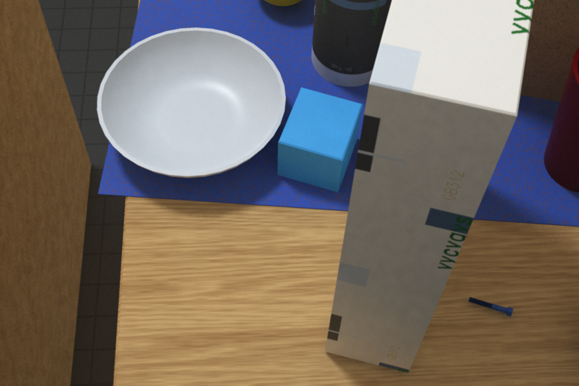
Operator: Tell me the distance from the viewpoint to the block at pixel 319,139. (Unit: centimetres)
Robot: It's about 58.8cm away.
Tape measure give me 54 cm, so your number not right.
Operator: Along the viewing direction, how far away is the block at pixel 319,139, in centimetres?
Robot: The answer is 54cm.
